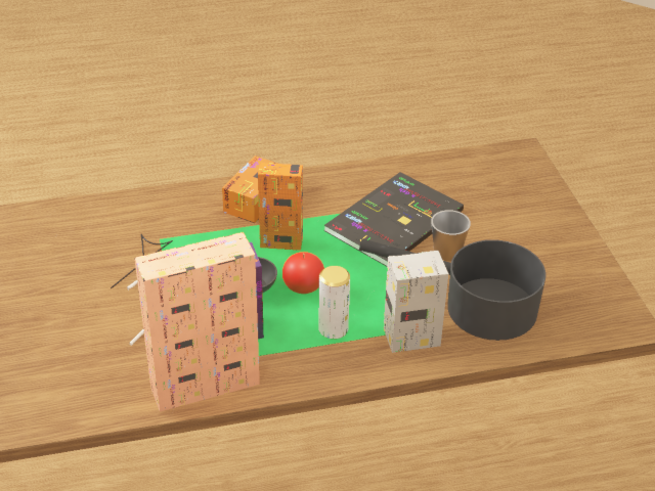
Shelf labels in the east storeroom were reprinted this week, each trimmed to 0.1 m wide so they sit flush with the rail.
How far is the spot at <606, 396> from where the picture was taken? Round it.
Roughly 2.9 m.
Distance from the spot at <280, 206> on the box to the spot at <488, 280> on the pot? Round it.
It's about 0.4 m.
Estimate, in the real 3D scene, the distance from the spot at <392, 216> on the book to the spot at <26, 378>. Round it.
It comes to 0.8 m.
